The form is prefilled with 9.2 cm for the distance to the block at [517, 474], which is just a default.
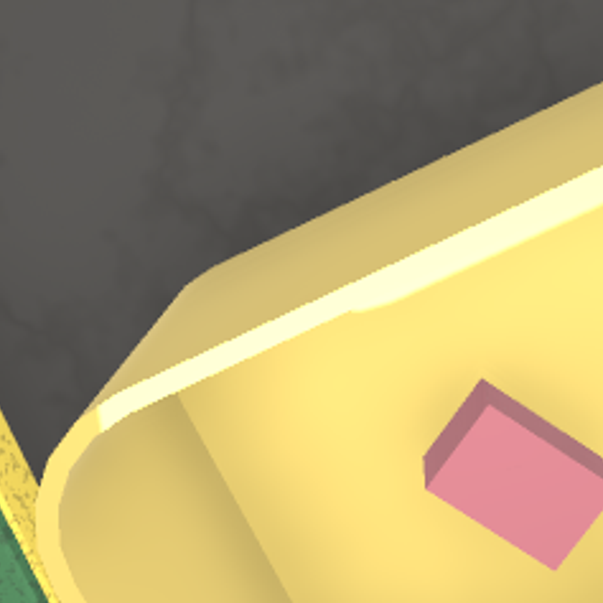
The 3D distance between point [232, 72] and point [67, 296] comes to 7.7 cm.
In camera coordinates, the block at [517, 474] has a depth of 23.4 cm.
